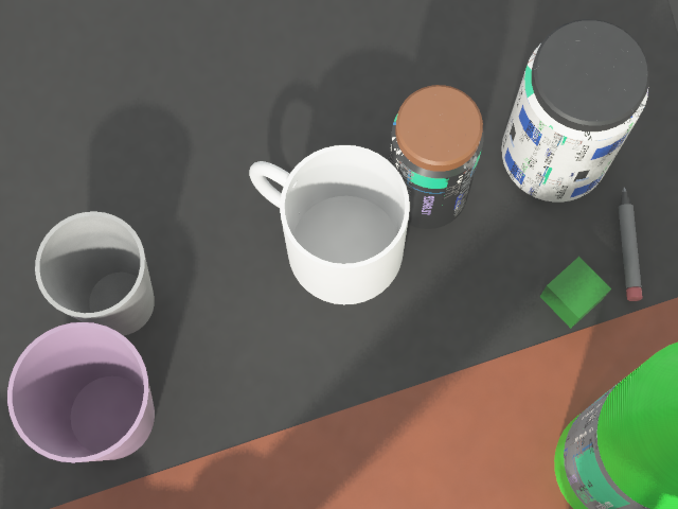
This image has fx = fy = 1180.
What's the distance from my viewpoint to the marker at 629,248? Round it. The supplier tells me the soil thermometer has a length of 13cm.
It's about 89cm away.

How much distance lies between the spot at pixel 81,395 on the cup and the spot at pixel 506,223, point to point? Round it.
Straight line: 34cm.

